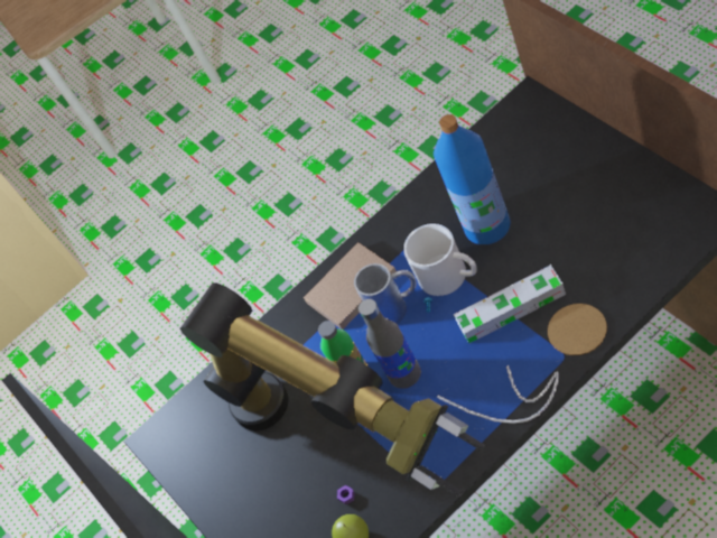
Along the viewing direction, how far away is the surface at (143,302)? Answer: The z-distance from the camera to the surface at (143,302) is 3.38 metres.
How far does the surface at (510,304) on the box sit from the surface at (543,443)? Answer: Straight-line distance, the surface at (510,304) on the box to the surface at (543,443): 0.68 metres.
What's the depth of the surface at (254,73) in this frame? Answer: The z-distance from the camera to the surface at (254,73) is 3.74 metres.
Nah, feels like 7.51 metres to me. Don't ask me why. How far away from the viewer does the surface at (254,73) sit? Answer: The distance between the lens and the surface at (254,73) is 3.74 metres.
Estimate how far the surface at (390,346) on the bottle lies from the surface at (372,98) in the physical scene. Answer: Measured point to point, the surface at (390,346) on the bottle and the surface at (372,98) are 1.54 metres apart.
